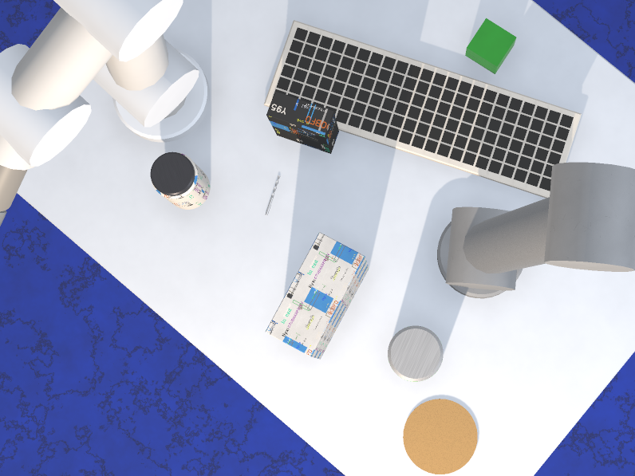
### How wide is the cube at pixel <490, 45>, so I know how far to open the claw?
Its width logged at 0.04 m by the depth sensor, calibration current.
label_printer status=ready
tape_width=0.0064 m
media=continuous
0.04 m

